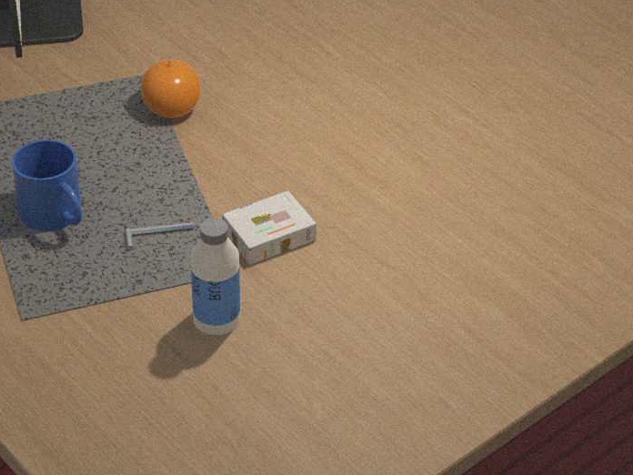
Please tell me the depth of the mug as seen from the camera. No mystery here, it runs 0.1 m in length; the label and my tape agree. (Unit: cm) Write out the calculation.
Real size ≈ 10.0 cm (your figure)
Opposite edges: (41, 140), (53, 230)
Apparent size = √((53 − 41)² + (230 − 140)²) = 91 px
Focal length ≈ 1570 px
Depth = focal length × real size / apparent size = 1570 × 10.0 / 91 = 172.5 cm
